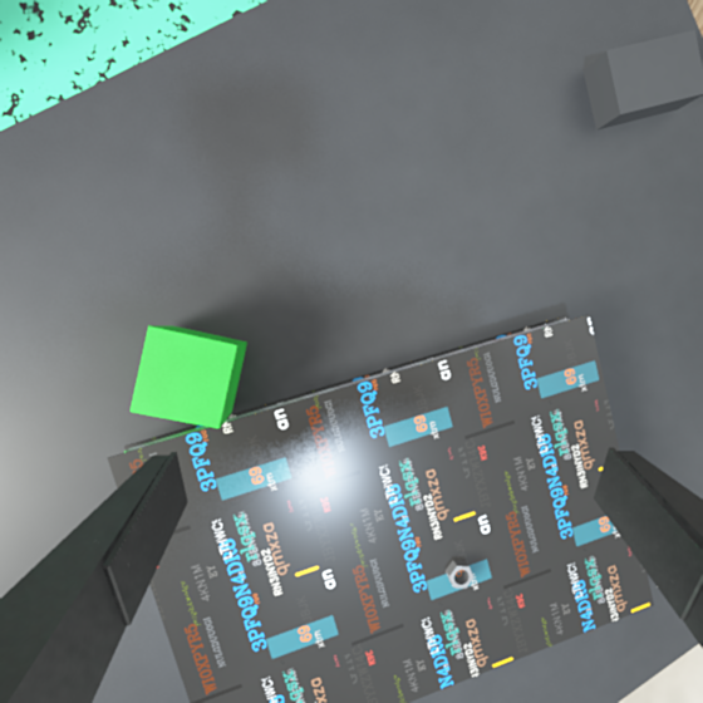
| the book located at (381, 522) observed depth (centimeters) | 18 |
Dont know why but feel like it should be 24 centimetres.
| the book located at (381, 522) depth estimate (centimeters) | 18 |
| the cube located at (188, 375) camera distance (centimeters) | 15 |
